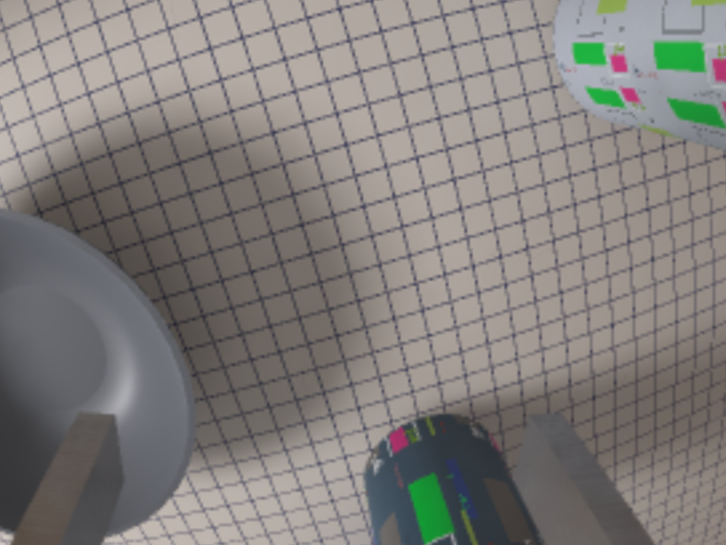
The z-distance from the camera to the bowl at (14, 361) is 23 centimeters.
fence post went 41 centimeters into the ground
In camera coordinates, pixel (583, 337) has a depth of 27 centimeters.
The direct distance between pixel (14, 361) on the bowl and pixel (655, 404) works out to 32 centimeters.
